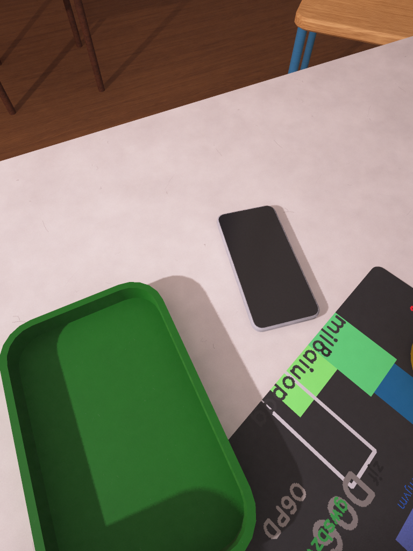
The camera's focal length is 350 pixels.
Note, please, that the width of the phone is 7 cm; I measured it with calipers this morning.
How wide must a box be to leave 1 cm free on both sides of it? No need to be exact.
Going by the figure you gave, it's 9 cm.
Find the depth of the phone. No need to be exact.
That's 36 cm.
